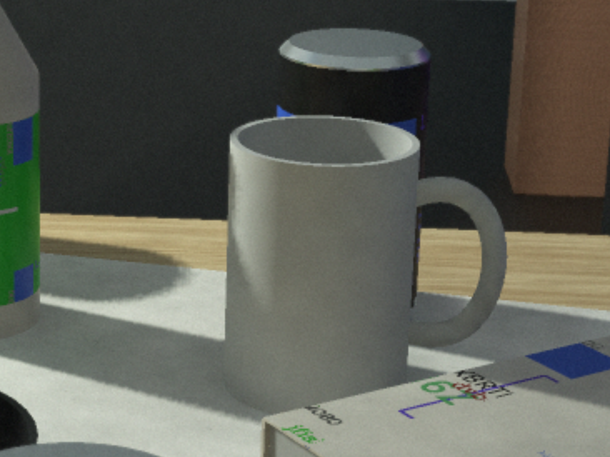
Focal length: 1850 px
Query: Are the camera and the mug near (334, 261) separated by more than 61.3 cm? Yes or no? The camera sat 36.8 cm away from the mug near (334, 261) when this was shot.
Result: no
